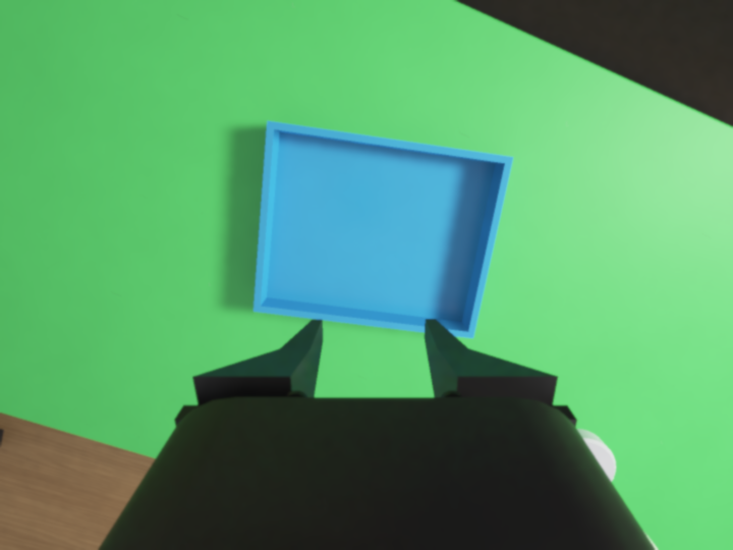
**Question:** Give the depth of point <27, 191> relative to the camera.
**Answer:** 39.1 centimeters

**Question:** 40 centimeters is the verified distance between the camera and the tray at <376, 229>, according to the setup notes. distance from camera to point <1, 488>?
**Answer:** 134.8 centimeters

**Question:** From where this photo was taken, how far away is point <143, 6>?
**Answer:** 35 centimeters

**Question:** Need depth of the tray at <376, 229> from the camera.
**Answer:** 40 centimeters

